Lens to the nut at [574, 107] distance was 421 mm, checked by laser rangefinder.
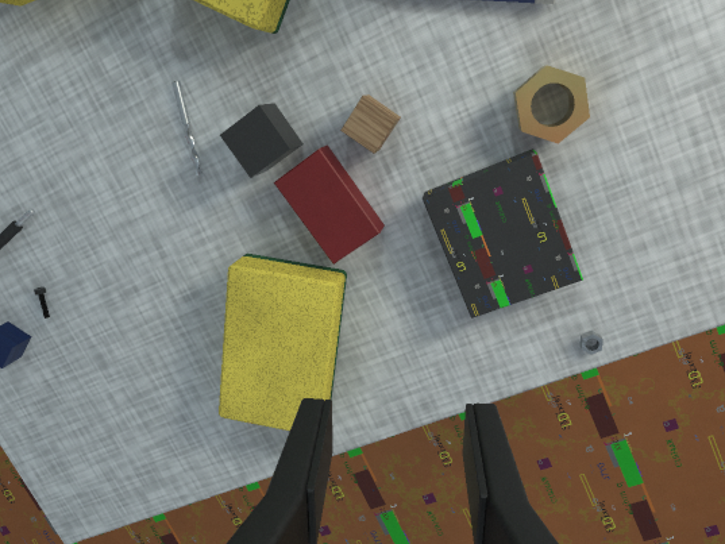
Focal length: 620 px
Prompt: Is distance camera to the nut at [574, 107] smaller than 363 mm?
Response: no

